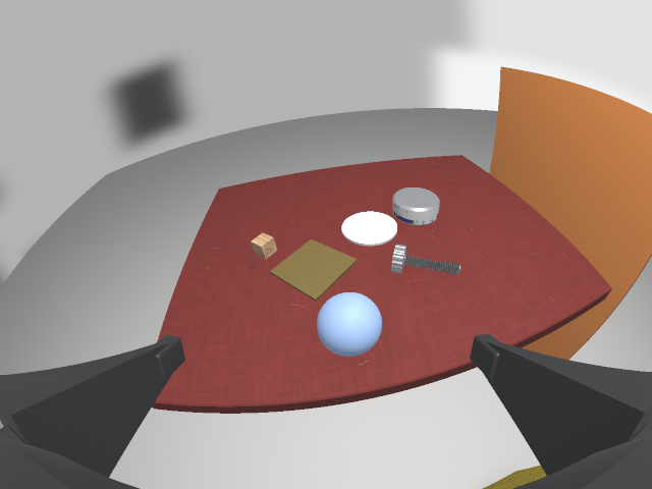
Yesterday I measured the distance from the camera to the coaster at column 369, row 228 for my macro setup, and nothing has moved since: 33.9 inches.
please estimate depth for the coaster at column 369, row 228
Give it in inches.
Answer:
33.9 inches
